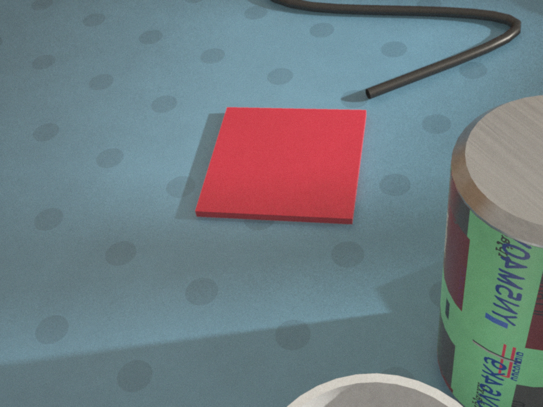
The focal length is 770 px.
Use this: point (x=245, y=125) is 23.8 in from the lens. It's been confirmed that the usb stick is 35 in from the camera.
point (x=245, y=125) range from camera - 23.8 in
